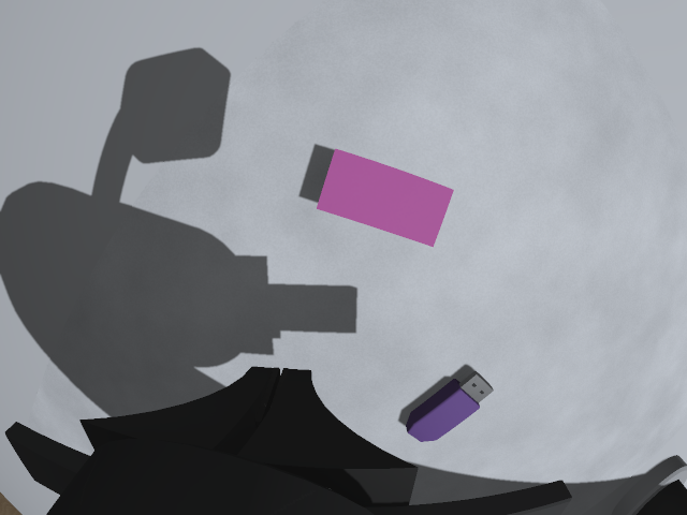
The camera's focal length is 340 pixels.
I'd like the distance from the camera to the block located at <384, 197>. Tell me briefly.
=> 3.9 inches from the camera.
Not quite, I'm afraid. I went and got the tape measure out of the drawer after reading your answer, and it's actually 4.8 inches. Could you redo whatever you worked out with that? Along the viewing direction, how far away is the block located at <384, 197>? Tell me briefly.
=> It's 4.8 inches away.
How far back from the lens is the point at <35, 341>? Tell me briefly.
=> That's 6.7 inches.
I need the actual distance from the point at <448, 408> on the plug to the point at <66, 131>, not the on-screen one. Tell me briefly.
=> Straight line: 10.1 inches.
